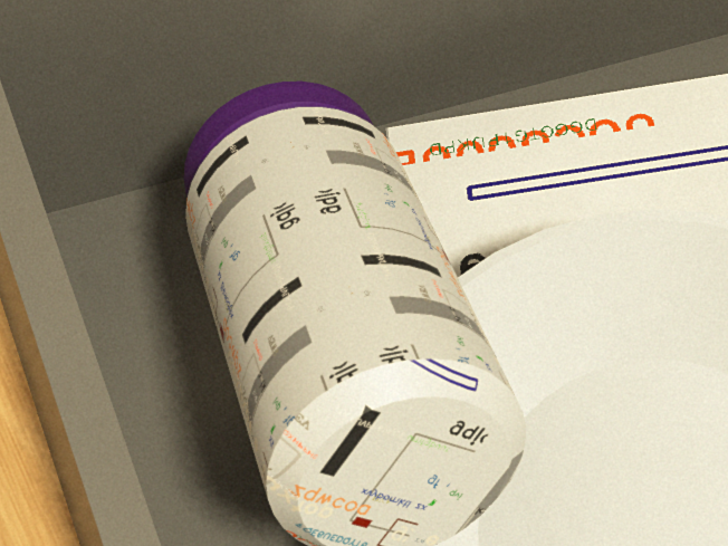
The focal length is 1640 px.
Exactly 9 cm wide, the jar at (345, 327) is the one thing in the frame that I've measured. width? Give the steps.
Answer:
Actual size = 9.0 cm, as given
So the width is 9.0 cm.
